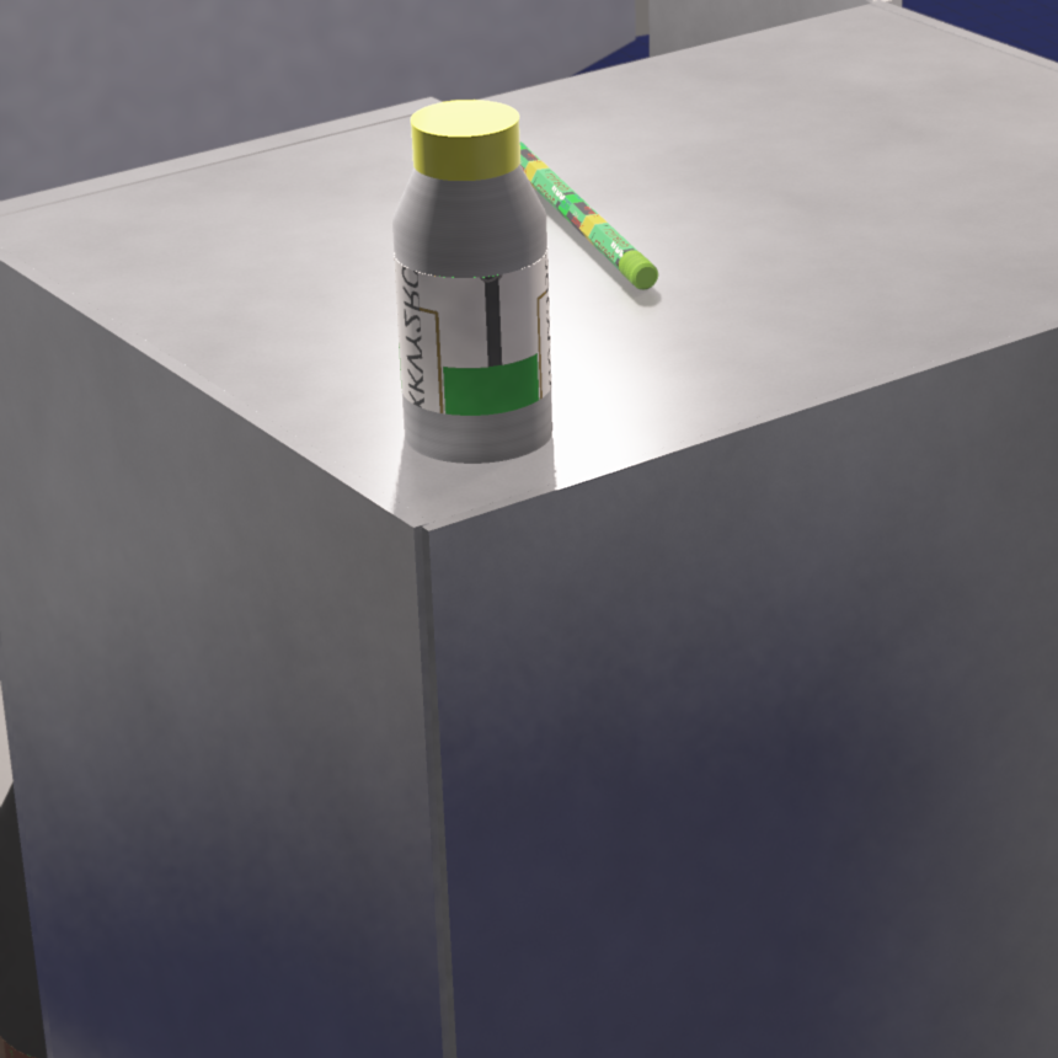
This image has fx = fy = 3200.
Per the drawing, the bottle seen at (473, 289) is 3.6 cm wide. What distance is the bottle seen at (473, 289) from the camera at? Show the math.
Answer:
Actual size ~ 3.6 cm (your figure)
Edge pixels: (395, 285), (547, 278)
Apparent size = sqrt((547 - 395)**2 + (285 - 278)**2) = 152 px
Distance from the camera = focal length * actual size / apparent size = 3200 * 3.6 / 152 = 75.8 cm
